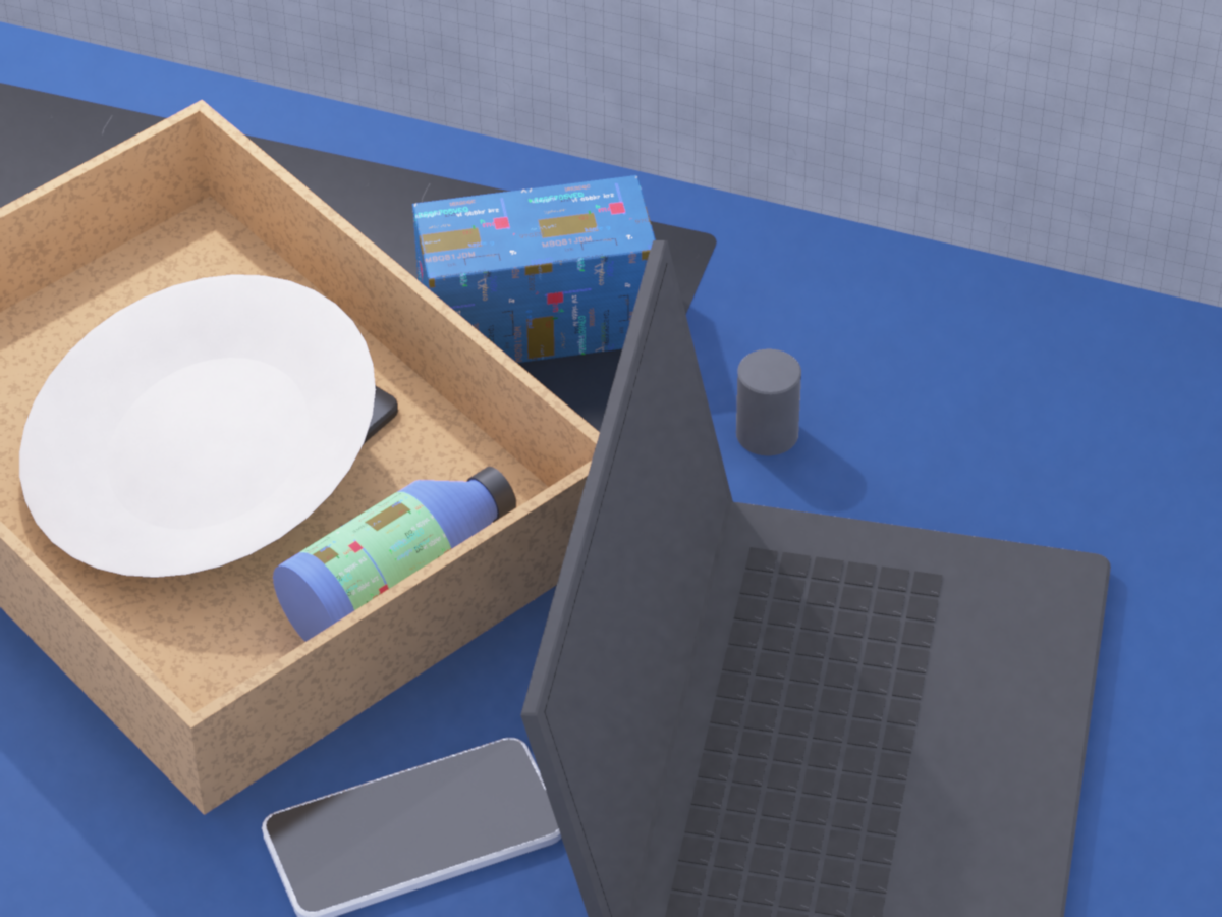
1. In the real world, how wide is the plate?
roughly 0.22m
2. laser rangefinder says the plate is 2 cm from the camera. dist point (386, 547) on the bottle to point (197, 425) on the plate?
roughly 0.18m
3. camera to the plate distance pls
2 cm can't be right. It looks like about 2.02m.
